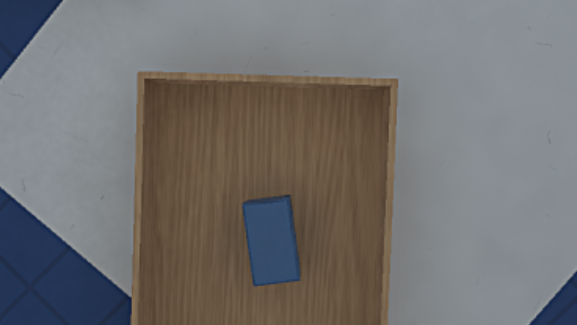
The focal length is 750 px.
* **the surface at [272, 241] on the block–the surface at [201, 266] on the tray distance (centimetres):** 6
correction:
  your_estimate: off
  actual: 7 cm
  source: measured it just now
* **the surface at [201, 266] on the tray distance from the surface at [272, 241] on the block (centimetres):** 7
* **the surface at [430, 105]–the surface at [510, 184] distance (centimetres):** 8
